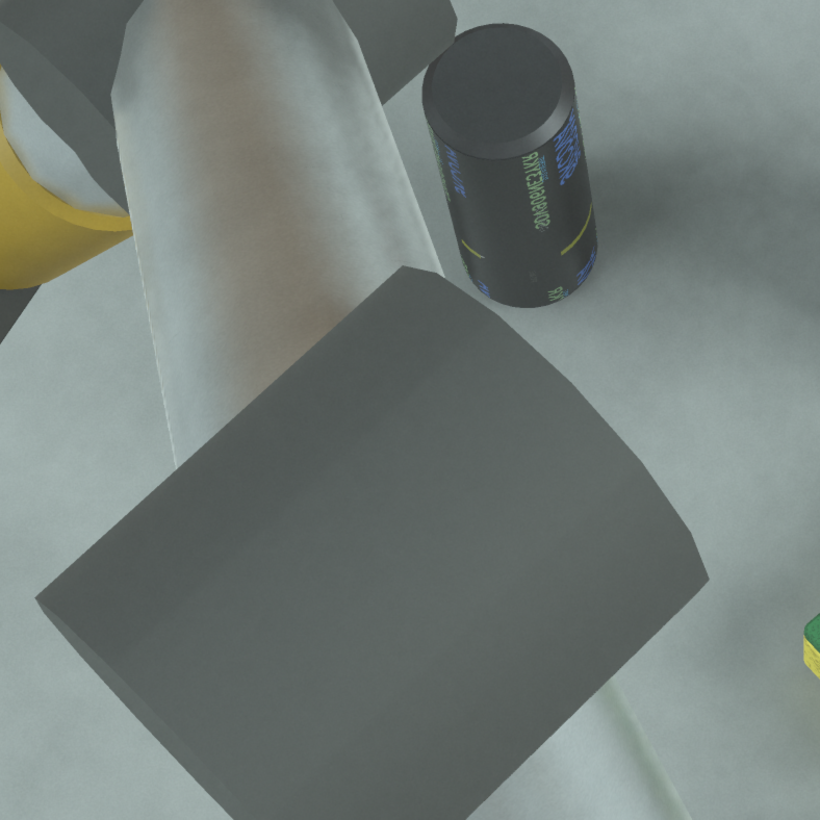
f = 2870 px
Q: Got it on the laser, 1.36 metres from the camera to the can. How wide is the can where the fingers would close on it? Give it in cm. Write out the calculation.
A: Depth = 136.0 cm (from the question)
Opposite edges: (442, 181), (584, 150)
Span in pixels = √((584 − 442)² + (181 − 150)²) = 145 px
True span = depth × span in pixels ÷ focal length = 136.0 × 145 ÷ 2870 = 6.9 cm
